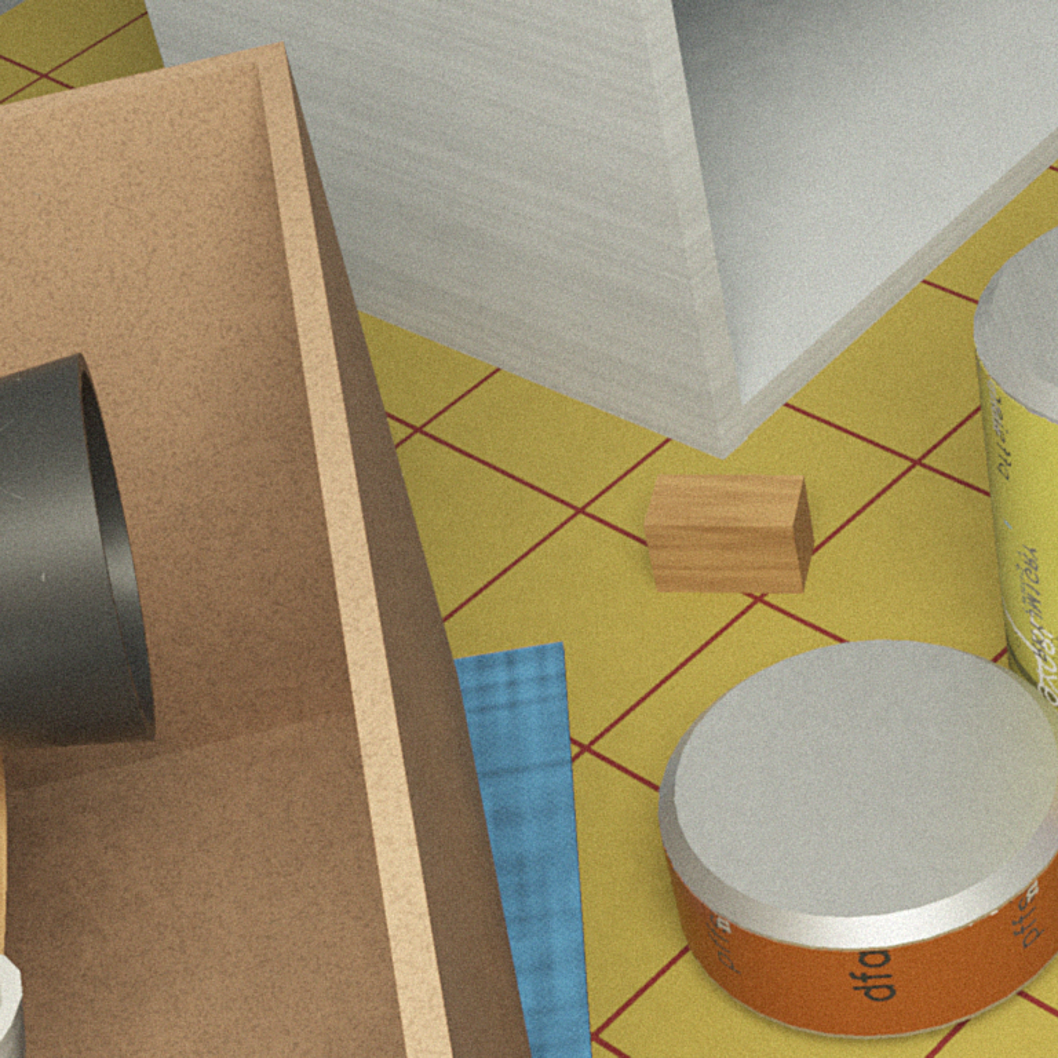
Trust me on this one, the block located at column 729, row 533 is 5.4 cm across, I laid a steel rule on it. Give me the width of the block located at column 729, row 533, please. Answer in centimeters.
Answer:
5.4
